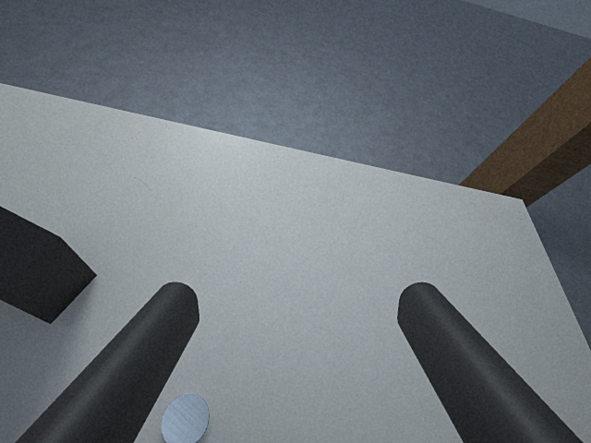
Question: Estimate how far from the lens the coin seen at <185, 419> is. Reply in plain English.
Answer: 14.7 cm or so.

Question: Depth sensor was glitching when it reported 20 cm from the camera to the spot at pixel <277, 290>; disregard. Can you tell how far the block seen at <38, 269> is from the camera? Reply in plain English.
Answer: Around 13.5 cm.

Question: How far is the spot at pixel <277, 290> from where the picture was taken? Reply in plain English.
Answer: I'd say 19.6 cm.

